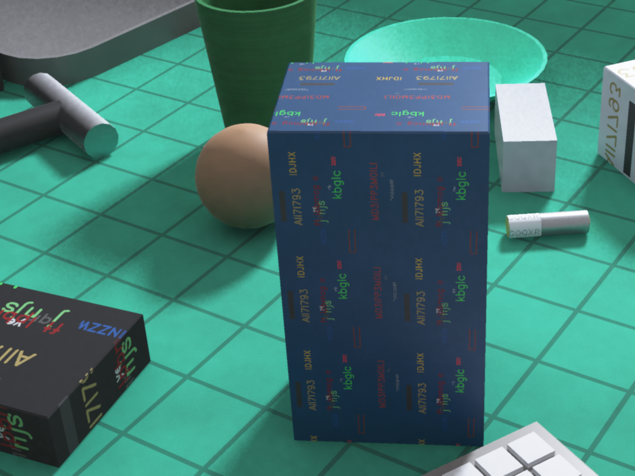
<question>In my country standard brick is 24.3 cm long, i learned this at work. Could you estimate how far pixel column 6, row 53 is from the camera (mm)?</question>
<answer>996</answer>
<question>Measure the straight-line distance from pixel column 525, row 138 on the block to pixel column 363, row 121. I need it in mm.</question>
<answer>291</answer>
